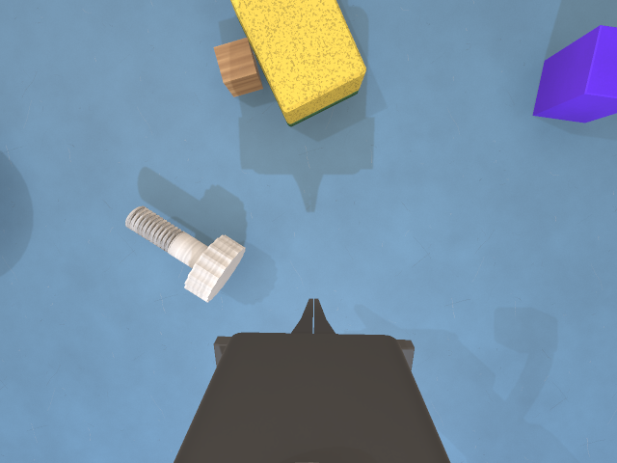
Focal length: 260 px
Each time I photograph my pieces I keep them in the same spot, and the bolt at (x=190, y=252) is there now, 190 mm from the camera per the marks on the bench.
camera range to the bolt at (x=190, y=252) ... 190 mm.
